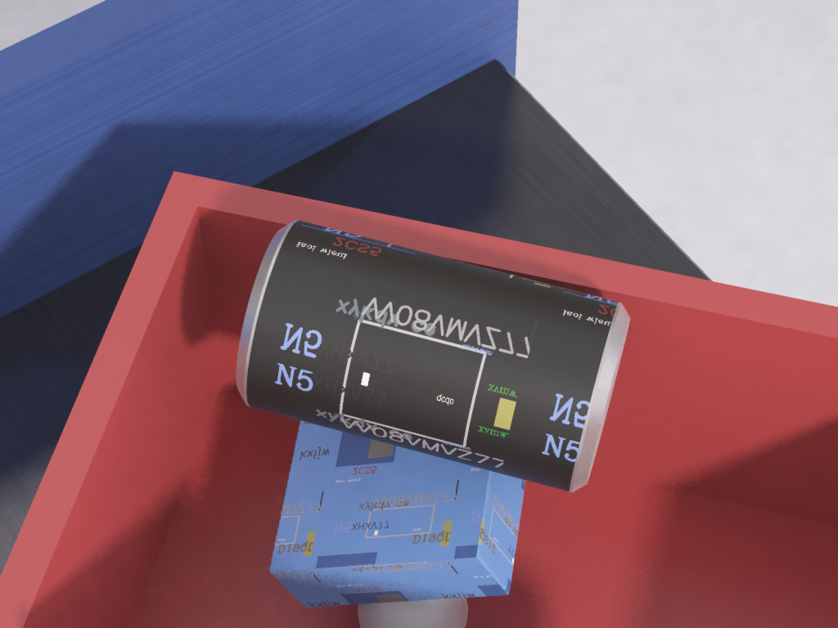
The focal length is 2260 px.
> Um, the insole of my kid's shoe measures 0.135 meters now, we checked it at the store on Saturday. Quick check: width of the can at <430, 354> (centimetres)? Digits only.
6.5
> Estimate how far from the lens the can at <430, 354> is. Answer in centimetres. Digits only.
73.4
